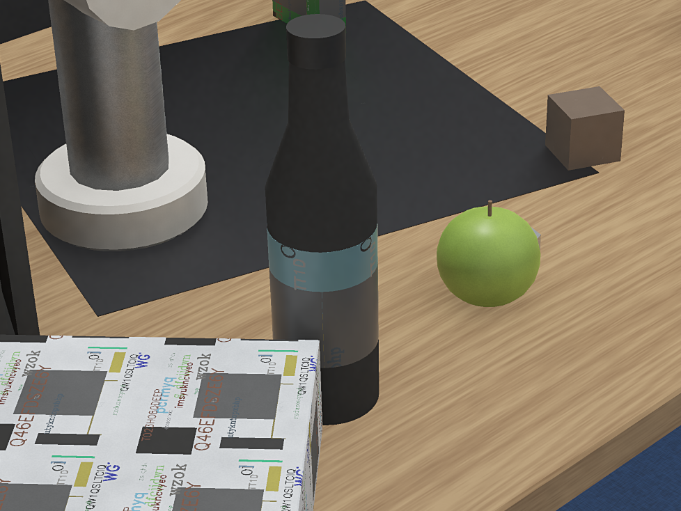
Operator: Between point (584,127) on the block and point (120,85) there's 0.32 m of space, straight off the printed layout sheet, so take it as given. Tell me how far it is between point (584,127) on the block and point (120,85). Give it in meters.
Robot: 0.32 m
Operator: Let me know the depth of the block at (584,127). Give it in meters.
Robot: Approximately 1.101 m
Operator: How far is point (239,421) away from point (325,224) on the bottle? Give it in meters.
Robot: Approximately 0.108 m
